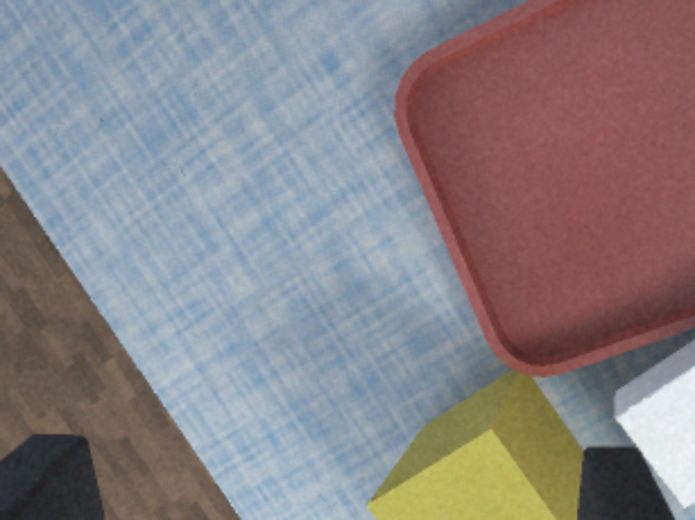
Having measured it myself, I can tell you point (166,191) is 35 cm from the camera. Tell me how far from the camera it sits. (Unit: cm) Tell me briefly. Using the given value, 35 cm.
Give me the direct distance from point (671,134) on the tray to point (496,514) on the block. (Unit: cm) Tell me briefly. Straight line: 16 cm.
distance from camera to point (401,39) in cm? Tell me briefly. 30 cm.
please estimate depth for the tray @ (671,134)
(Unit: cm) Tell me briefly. 26 cm from the camera.
